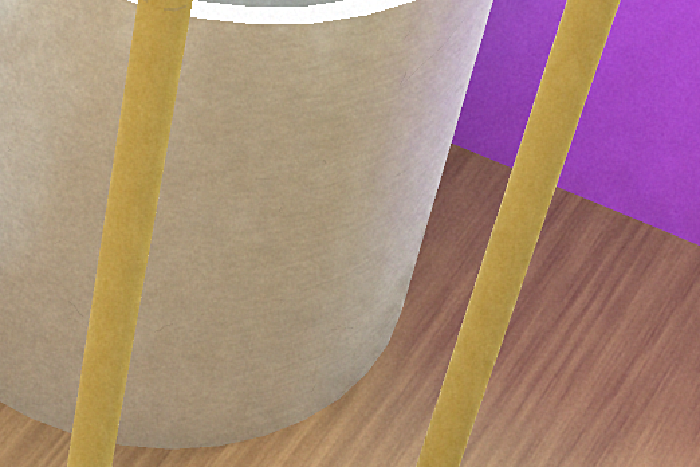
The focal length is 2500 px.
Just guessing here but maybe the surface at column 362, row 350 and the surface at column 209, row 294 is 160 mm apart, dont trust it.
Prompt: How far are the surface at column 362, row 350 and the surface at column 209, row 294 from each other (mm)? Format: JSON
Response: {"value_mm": 41}

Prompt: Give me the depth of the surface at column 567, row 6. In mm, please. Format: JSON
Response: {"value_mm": 256}

